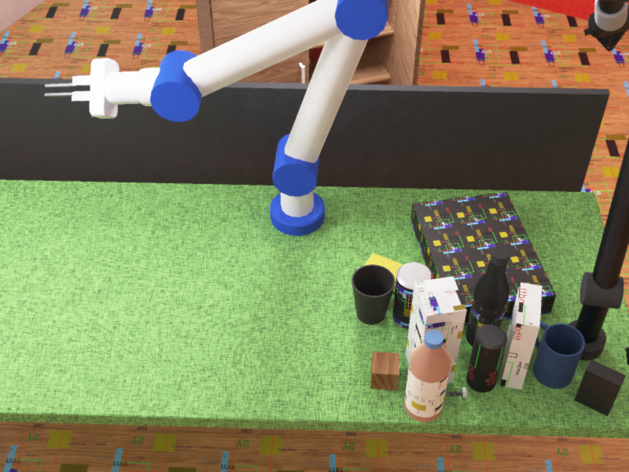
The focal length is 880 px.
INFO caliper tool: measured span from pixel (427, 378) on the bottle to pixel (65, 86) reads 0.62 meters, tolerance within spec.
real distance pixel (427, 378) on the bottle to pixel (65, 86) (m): 0.62
